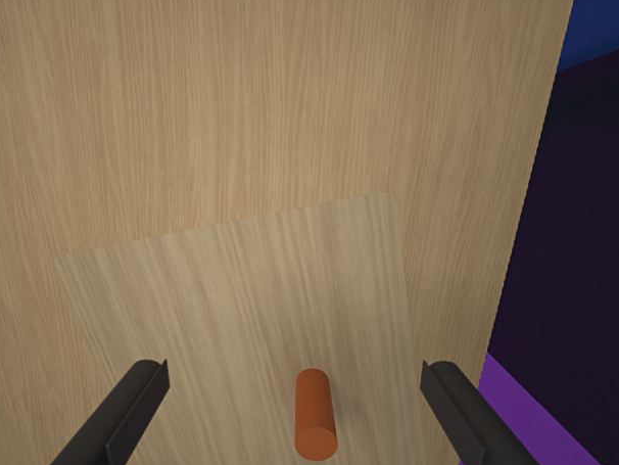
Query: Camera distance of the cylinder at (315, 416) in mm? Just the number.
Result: 249
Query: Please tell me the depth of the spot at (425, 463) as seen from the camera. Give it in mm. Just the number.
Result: 345
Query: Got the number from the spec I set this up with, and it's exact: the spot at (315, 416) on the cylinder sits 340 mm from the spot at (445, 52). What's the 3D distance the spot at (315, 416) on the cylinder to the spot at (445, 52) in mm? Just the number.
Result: 340
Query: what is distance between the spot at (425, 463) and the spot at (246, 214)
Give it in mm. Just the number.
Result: 376
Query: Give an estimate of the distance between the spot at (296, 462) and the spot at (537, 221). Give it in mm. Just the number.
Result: 711
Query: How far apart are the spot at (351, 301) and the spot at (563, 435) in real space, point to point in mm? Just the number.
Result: 1943
